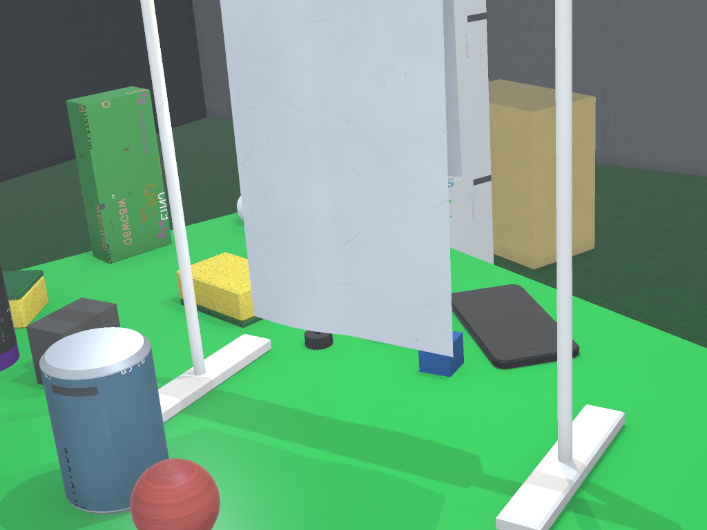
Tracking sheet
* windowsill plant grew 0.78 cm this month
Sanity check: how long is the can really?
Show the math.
Distance from the camera ≈ 72.4 cm
Opposite edges: (90, 330), (126, 511)
Apparent size = √((126 − 90)² + (511 − 330)²) = 185 px
Focal length ≈ 1060 px
Actual size = distance from the camera × apparent size / focal length = 72.4 × 185 / 1060 = 12.6 cm
